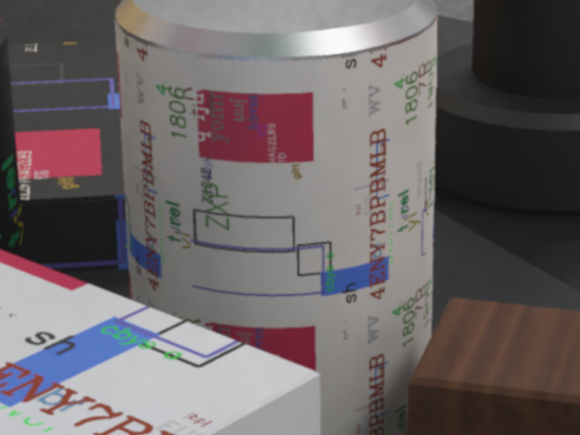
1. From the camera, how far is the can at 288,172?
39.2 cm
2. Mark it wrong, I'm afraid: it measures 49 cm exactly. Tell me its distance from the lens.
49 cm
